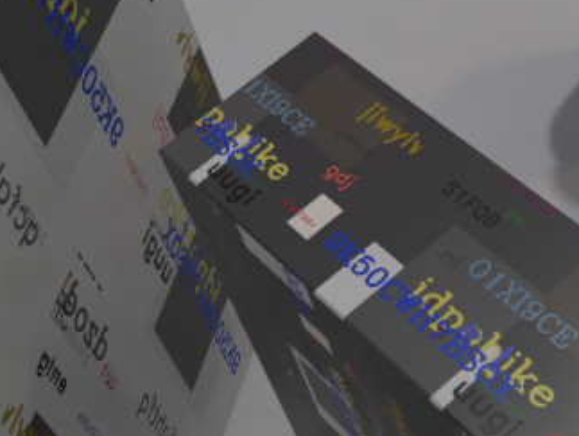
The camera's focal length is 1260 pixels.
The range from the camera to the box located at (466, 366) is 30 centimetres.
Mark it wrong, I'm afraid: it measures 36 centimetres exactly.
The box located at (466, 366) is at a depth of 36 centimetres.
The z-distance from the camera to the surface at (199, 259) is 60 centimetres.
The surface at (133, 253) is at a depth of 54 centimetres.
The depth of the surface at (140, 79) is 53 centimetres.
